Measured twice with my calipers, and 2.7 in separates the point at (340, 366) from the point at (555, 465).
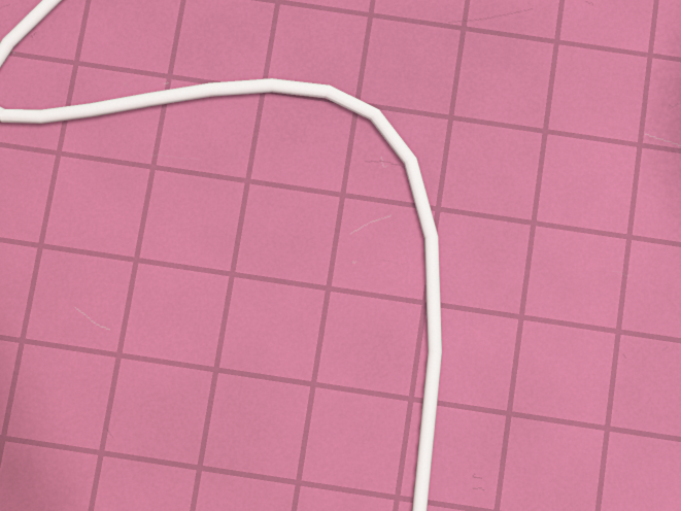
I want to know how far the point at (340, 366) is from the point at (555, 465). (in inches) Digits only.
2.7
